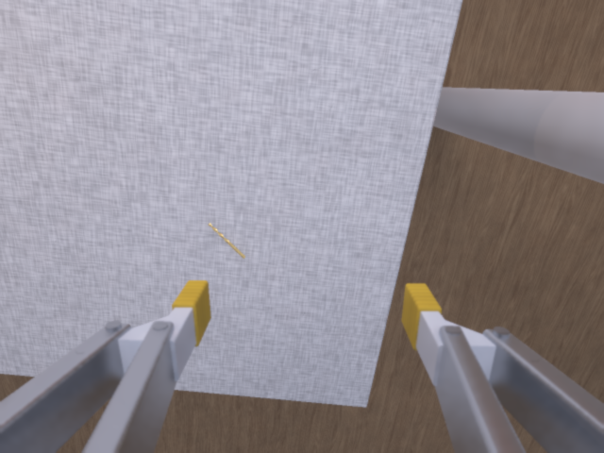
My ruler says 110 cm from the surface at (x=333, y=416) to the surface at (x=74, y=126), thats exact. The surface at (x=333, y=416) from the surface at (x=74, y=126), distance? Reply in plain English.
Measured in 3D, the distance from the surface at (x=333, y=416) to the surface at (x=74, y=126) is 110 cm.
